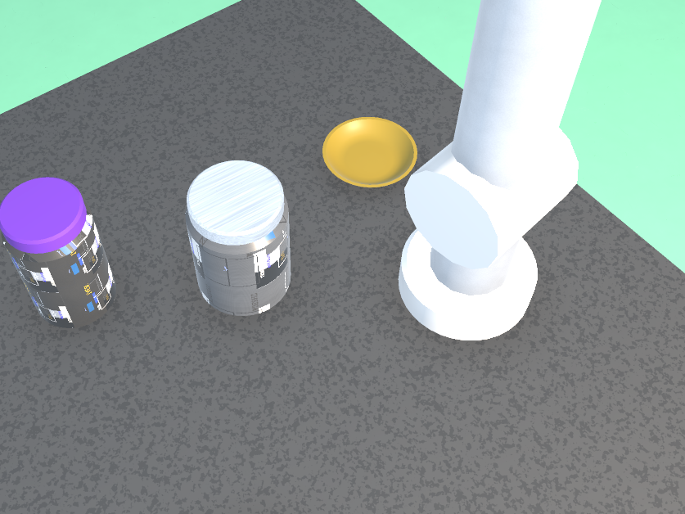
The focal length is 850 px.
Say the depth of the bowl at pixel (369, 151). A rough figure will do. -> 78 cm
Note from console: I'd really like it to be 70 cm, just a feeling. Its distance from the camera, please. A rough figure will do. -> 78 cm
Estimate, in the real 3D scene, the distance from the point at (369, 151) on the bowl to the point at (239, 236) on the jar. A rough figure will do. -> 23 cm
